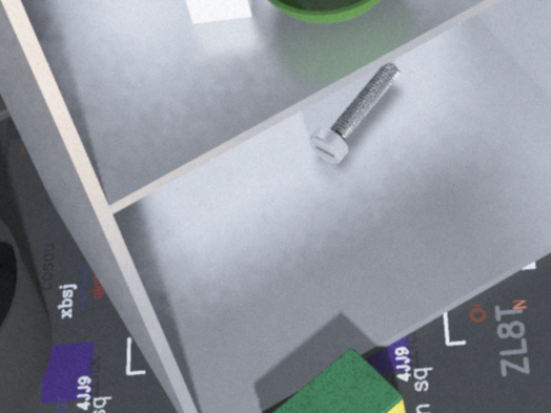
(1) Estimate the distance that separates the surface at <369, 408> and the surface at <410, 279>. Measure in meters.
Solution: 0.12m
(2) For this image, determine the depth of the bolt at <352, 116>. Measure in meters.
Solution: 1.37m
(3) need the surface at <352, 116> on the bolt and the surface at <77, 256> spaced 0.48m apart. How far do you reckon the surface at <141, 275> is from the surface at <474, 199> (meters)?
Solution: 0.26m
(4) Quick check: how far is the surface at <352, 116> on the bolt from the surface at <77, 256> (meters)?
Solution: 0.24m
